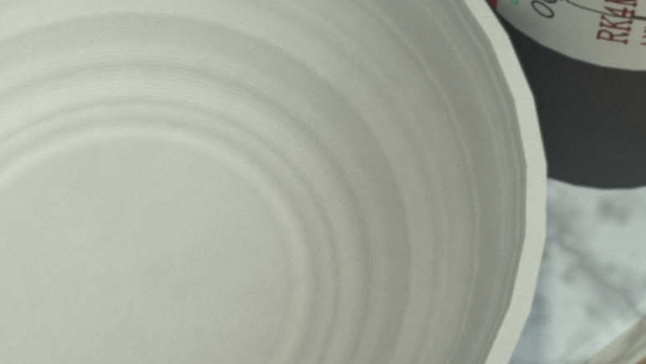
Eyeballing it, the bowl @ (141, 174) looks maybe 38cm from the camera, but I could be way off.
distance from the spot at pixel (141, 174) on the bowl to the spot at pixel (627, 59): 9.2cm
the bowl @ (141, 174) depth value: 28.3cm
